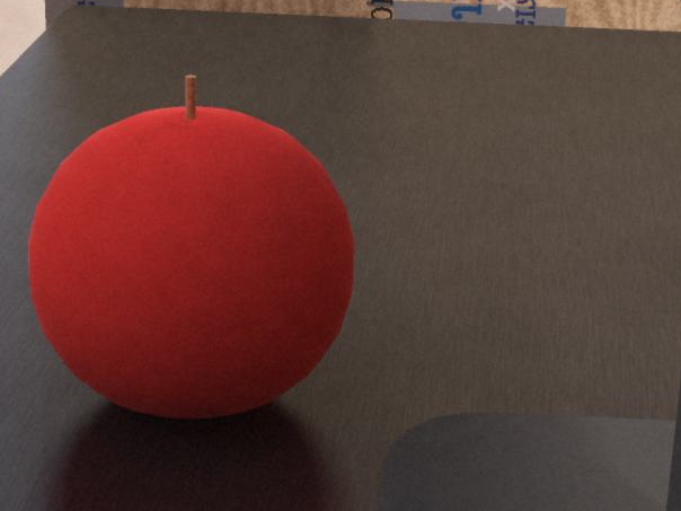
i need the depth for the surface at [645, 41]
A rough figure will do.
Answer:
About 0.8 m
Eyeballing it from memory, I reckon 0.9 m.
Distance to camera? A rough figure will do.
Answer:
About 0.8 m
